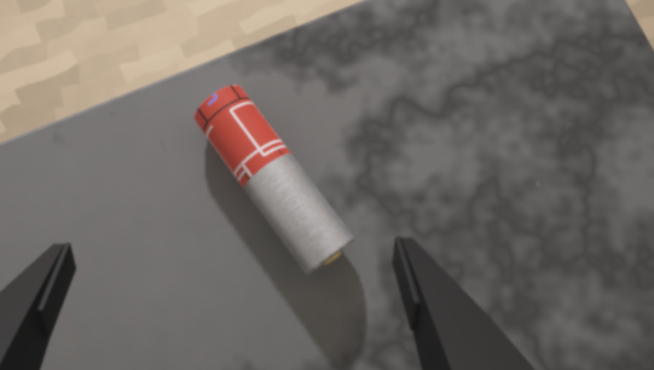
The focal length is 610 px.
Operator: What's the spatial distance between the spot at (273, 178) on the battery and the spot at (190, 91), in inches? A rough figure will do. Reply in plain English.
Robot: Straight line: 2 inches.
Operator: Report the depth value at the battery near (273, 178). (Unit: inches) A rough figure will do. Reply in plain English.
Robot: Around 8 inches.
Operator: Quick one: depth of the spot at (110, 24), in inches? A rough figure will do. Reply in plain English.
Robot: It's about 45 inches away.
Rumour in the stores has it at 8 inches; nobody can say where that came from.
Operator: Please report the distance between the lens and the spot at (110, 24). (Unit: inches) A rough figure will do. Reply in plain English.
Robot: 45 inches from the camera.
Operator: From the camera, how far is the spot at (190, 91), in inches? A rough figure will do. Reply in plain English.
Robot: Maybe 9 inches.
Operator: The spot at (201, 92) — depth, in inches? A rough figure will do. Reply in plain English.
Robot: 9 inches from the camera.
